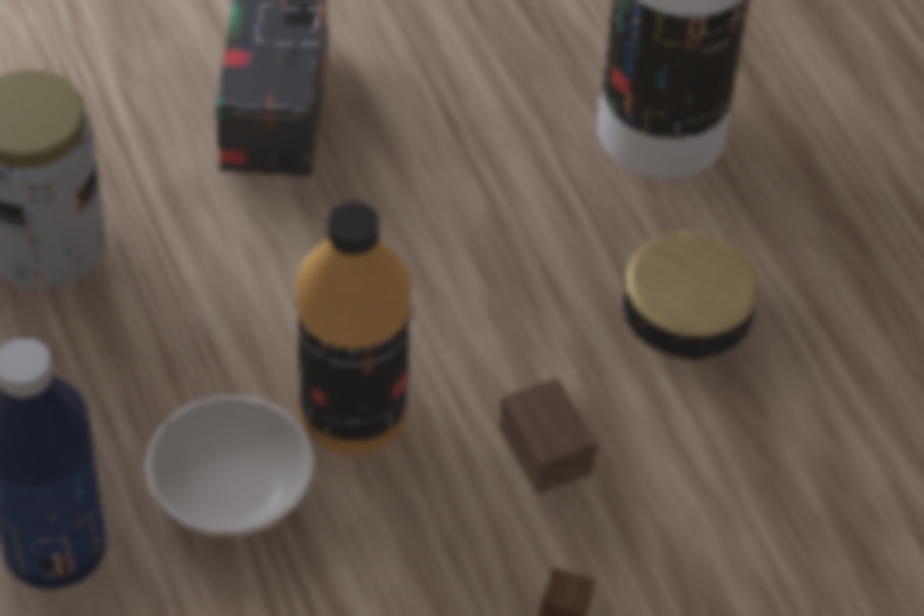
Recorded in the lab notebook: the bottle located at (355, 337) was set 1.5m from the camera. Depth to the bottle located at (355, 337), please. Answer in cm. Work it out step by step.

Depth = 150.0 cm (given)
Answer: 150.0 cm
